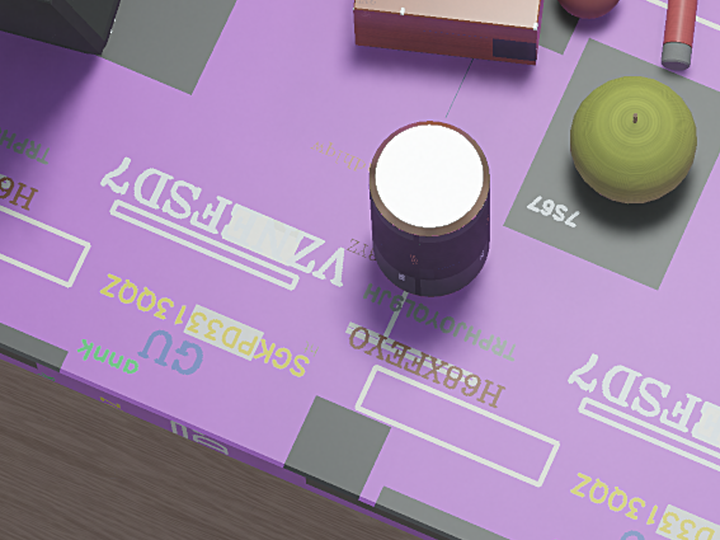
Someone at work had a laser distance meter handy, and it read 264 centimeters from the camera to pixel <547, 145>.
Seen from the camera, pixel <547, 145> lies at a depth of 264 centimeters.
